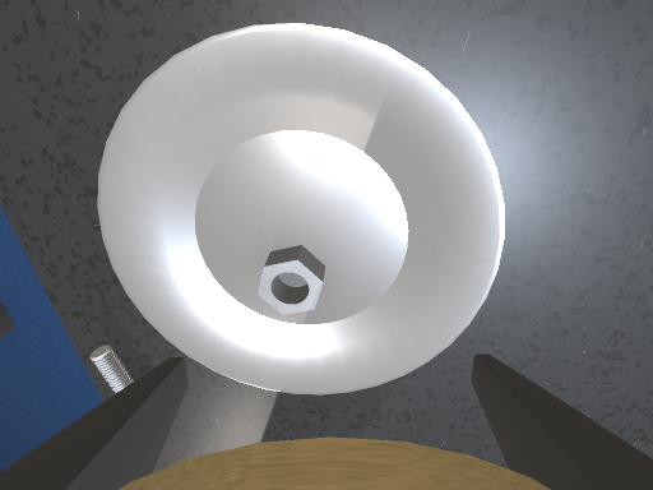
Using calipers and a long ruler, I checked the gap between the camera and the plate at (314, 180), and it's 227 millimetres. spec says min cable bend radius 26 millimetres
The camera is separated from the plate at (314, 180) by 227 millimetres.
